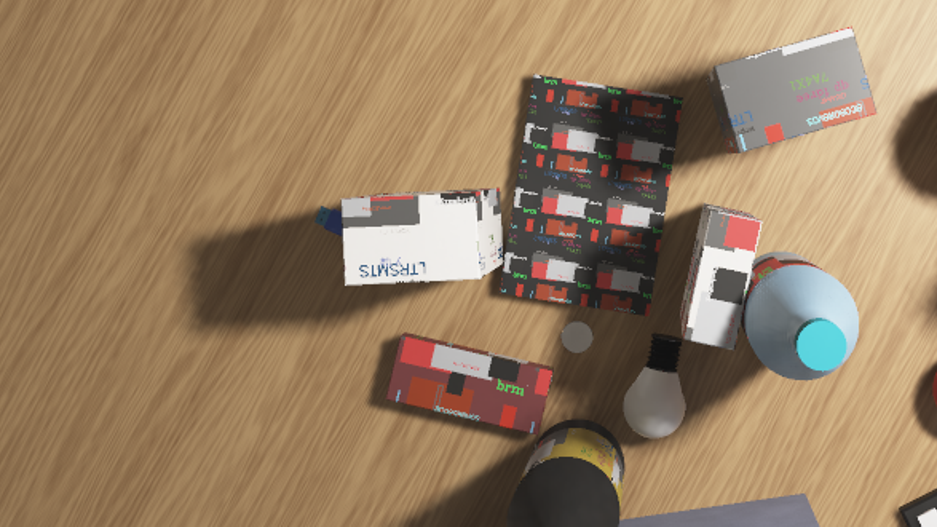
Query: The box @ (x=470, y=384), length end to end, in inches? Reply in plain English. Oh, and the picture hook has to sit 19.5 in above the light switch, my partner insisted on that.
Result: Roughly 4.8 in at its longest.
